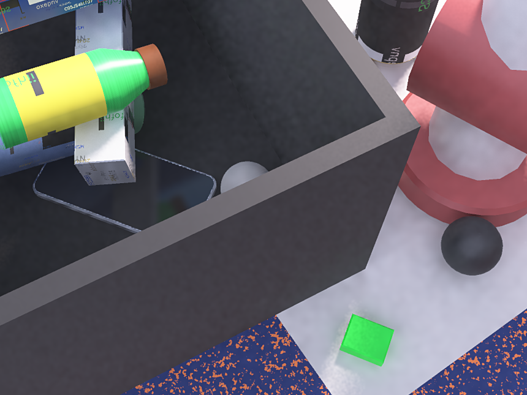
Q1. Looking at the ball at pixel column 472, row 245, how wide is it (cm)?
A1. about 4.5 centimeters

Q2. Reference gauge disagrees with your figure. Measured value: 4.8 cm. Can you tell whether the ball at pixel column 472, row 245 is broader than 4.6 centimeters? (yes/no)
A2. yes

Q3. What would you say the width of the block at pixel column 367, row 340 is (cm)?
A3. about 3.6 centimeters

